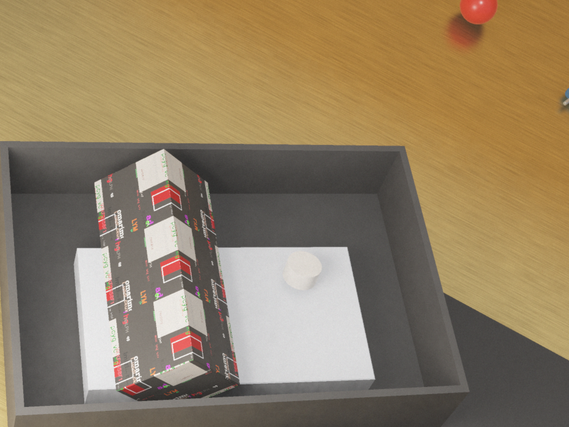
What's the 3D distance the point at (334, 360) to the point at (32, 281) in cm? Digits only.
27.5
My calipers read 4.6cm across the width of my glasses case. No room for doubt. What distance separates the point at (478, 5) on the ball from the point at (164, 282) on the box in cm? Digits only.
56.5
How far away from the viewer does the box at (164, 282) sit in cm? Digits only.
103.5
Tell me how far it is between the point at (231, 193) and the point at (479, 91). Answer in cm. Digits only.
33.2
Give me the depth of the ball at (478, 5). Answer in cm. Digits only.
140.4
